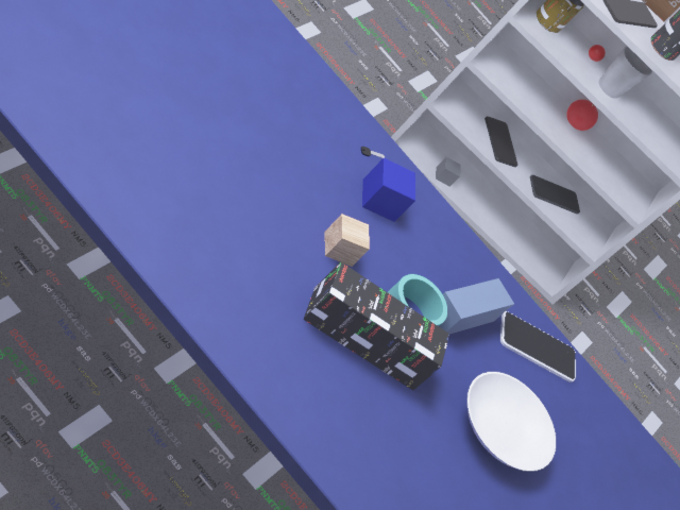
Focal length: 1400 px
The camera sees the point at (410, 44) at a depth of 380 cm.
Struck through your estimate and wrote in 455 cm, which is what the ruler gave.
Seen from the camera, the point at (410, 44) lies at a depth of 455 cm.
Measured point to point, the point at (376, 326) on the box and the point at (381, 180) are 38 cm apart.
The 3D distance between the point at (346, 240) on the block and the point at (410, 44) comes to 211 cm.
